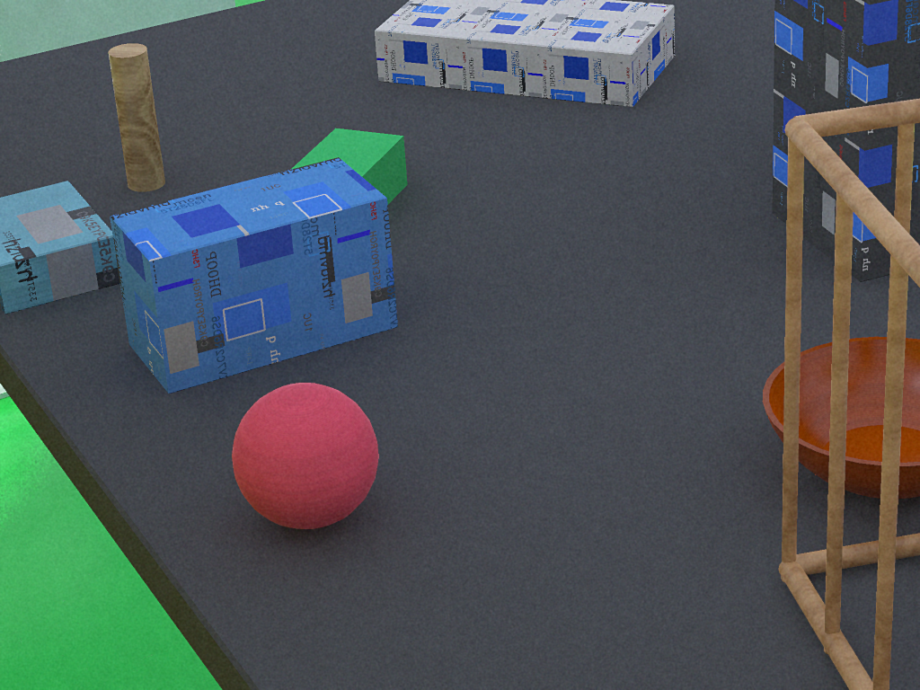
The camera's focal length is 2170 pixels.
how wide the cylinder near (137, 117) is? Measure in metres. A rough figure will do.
0.02 meters
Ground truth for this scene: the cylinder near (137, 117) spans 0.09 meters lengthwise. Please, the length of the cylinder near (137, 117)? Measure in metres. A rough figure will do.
0.09 meters
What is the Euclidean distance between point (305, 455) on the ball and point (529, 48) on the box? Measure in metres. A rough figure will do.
0.52 meters
